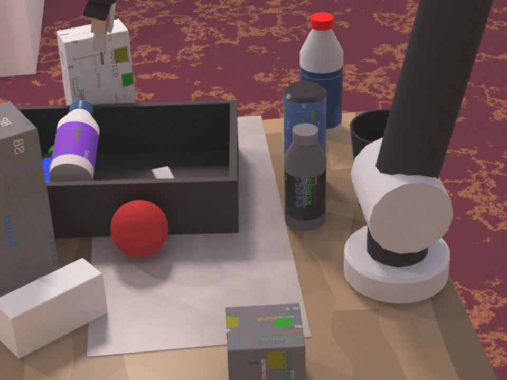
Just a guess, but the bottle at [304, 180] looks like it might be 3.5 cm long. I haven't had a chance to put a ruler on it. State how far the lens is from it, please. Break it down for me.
Actual size ~ 13.2 cm
Edges: (305, 123), (305, 230)
Apparent size = 230 - 123 = 107 px
Focal length ~ 1060 px
Depth = focal length * actual size / apparent size = 1060 * 13.2 / 107 = 130.8 cm
